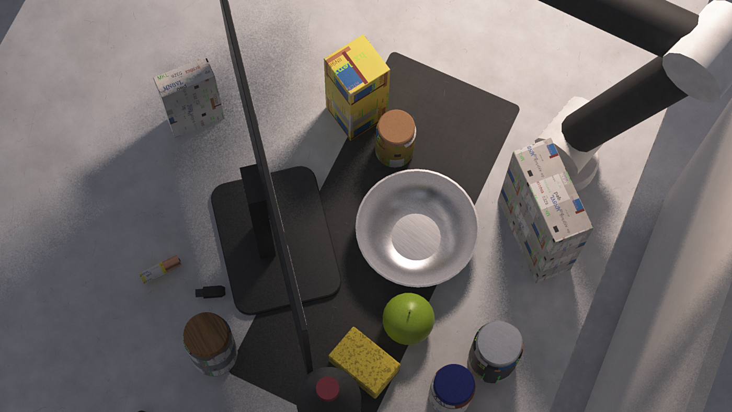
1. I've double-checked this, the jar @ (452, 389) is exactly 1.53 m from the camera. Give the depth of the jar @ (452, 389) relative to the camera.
1.53 m
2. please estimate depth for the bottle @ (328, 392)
1.36 m
